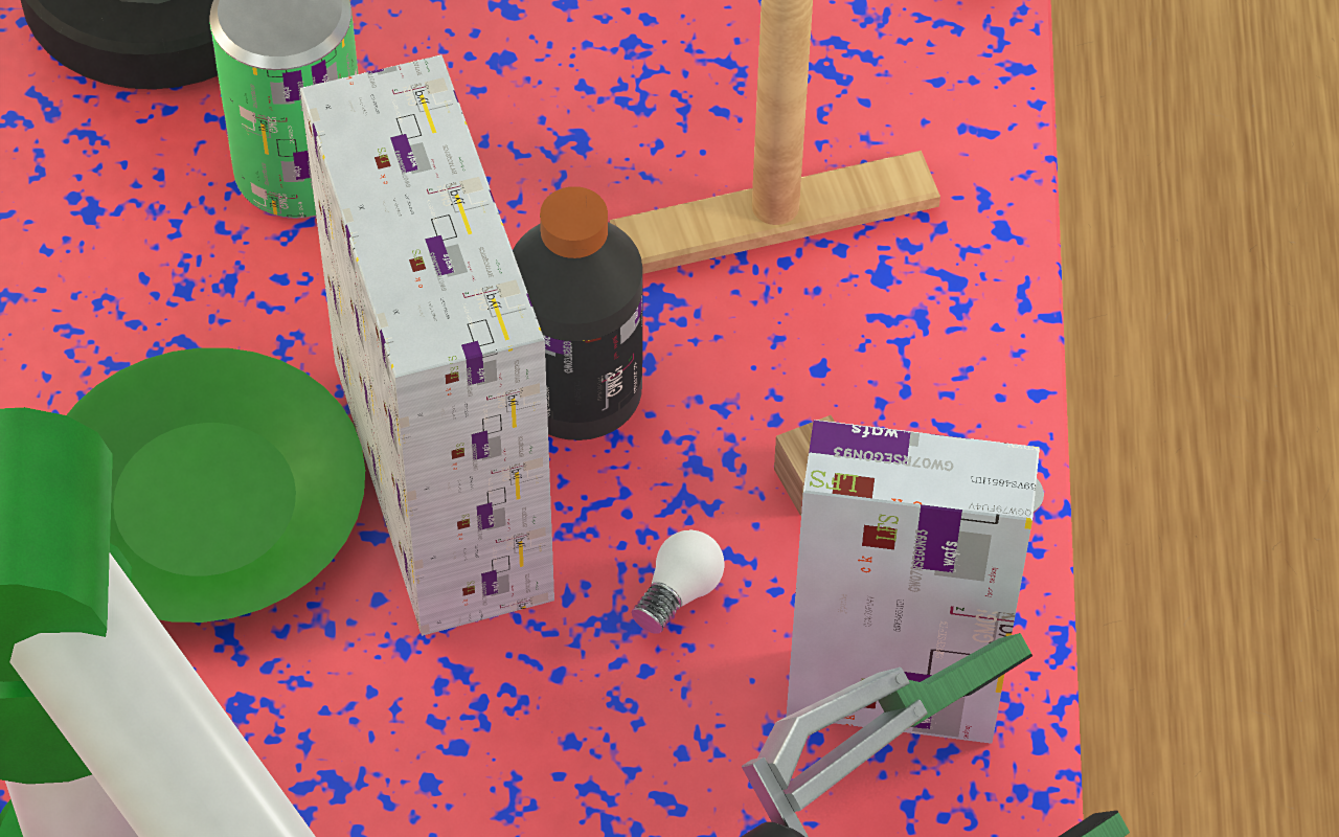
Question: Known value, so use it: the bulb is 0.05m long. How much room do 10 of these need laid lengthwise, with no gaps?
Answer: 0.5m

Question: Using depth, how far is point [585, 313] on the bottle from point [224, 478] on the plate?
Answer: ~0.2m

